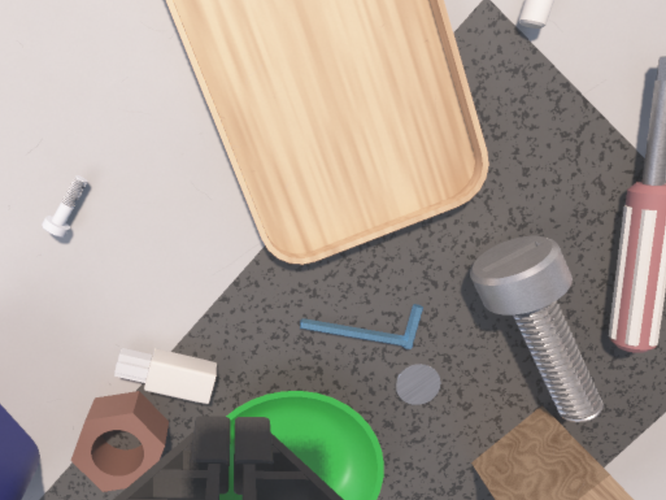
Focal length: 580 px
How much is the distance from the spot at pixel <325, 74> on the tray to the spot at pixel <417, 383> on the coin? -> 15.6 centimetres
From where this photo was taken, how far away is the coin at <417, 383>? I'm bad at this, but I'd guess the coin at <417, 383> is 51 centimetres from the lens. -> 29.9 centimetres
